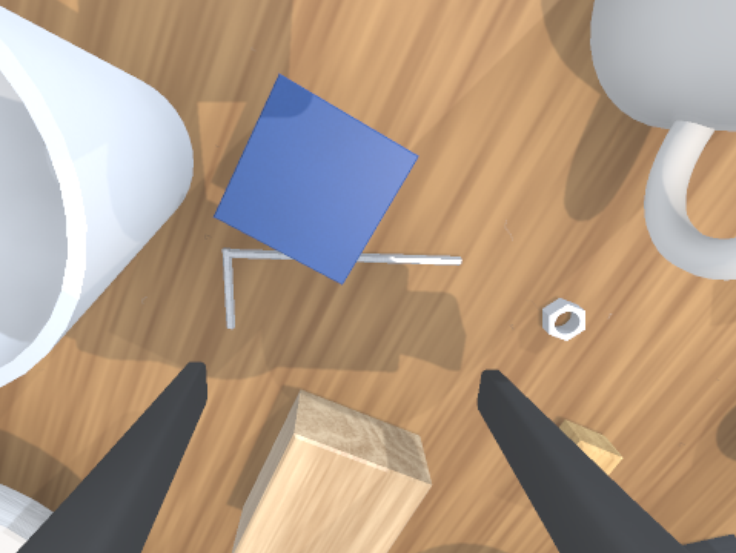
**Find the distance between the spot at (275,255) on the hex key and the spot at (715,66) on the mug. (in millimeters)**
128 millimeters.

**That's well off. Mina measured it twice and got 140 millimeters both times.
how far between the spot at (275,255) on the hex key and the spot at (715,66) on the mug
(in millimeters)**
140 millimeters.

